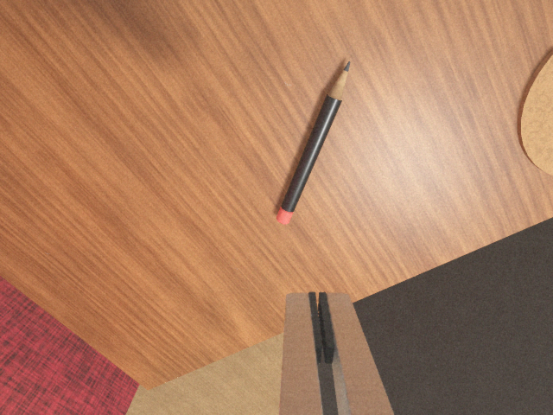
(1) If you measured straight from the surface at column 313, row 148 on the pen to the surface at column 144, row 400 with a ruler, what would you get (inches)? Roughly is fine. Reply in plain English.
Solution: The surface at column 313, row 148 on the pen and the surface at column 144, row 400 are 81 inches apart.
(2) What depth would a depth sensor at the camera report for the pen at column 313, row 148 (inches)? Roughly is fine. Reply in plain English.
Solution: Relative to the camera, the pen at column 313, row 148 sits at a depth of 8 inches.
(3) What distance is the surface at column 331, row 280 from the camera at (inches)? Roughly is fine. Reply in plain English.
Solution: The z-distance from the camera to the surface at column 331, row 280 is 11 inches.
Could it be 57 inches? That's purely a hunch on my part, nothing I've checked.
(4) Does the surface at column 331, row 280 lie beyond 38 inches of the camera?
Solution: No
